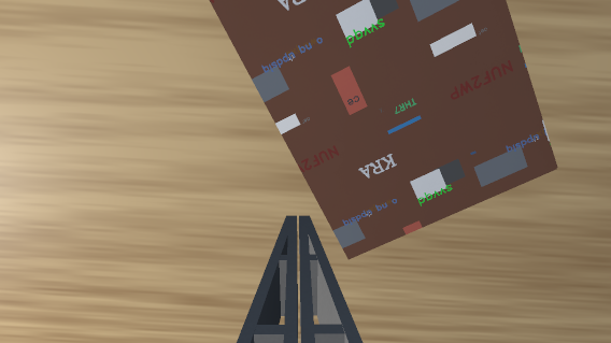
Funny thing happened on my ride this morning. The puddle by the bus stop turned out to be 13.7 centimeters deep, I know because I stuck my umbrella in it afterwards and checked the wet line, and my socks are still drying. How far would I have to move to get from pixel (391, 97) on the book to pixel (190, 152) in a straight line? Approximately 11.5 centimeters.
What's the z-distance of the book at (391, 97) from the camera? Depth: 19.3 centimeters.
